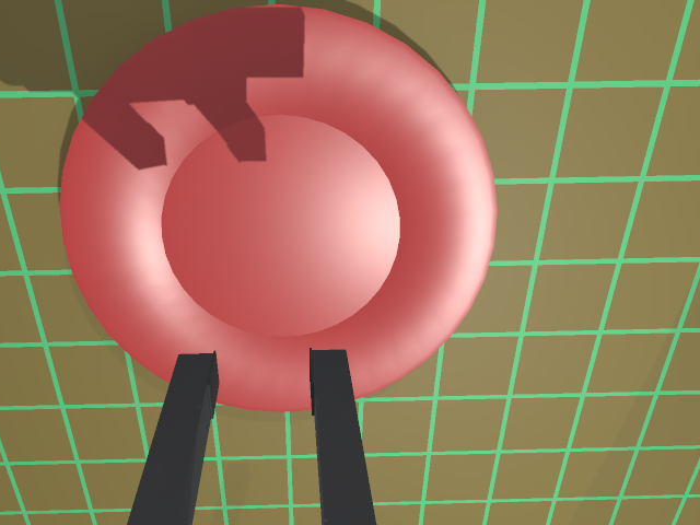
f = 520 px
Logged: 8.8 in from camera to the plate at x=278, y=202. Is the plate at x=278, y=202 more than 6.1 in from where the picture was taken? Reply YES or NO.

YES

